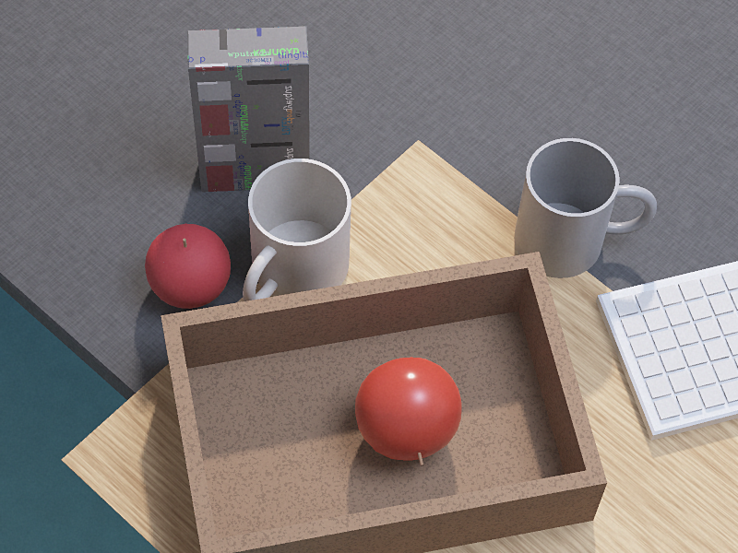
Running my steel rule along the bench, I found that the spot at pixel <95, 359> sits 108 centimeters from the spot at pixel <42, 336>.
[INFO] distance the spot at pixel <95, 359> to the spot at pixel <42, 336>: 108 centimeters
